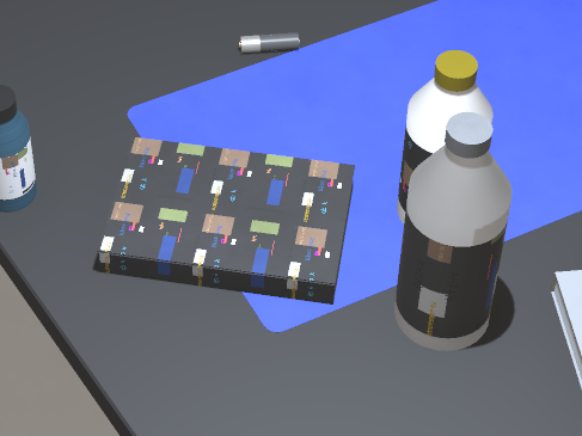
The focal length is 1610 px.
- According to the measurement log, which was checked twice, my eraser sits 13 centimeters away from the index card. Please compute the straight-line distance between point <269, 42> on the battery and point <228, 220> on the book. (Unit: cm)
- Approx. 21.7 centimeters
